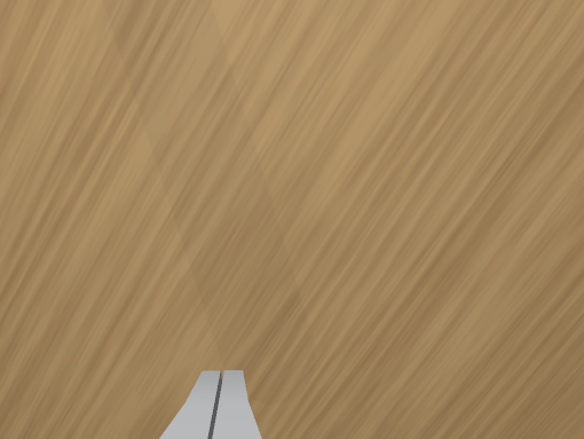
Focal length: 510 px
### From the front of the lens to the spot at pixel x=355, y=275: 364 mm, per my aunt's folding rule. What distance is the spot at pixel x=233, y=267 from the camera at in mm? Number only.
358

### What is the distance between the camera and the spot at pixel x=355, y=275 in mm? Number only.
364

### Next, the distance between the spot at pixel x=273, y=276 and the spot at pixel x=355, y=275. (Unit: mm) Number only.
59

